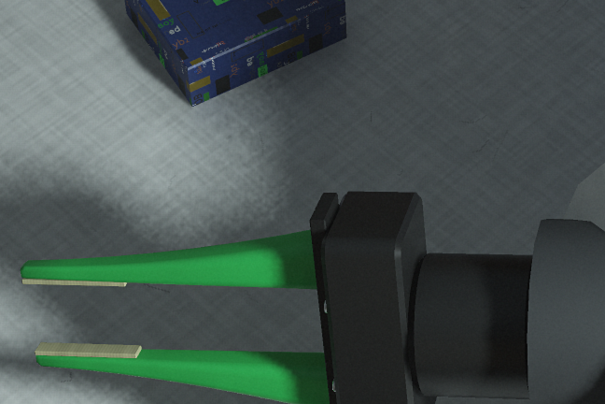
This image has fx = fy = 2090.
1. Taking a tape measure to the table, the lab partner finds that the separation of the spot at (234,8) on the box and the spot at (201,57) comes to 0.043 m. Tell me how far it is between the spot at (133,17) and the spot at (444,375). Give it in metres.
approximately 0.422 m
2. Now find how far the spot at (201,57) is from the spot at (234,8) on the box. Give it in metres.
0.043 m
